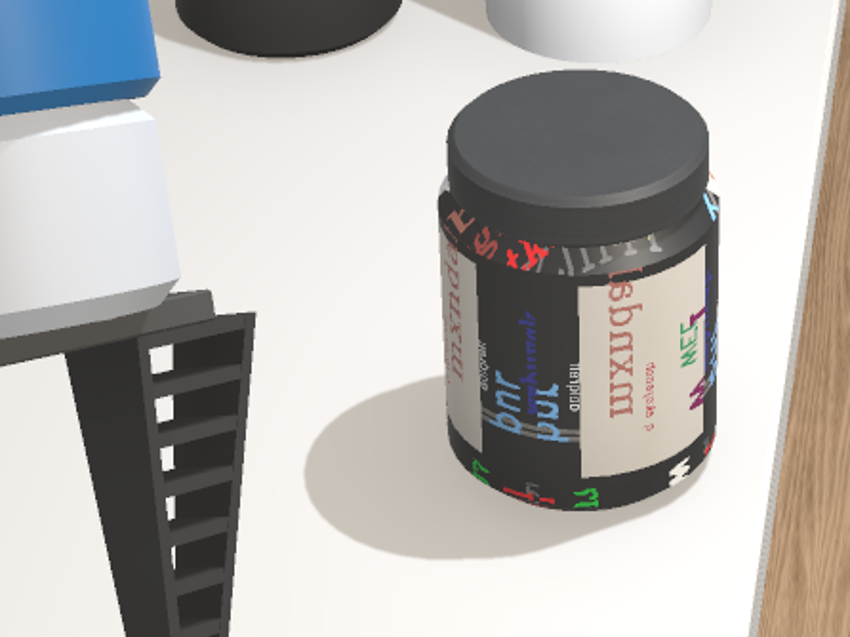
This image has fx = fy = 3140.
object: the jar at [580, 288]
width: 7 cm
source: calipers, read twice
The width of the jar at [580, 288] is 7 cm.
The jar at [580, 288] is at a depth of 78 cm.
